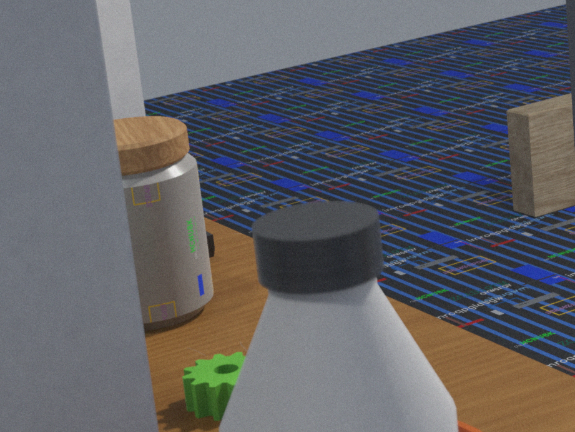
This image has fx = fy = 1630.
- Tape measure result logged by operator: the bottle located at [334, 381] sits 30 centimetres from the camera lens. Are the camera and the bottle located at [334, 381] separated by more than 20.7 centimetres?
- yes
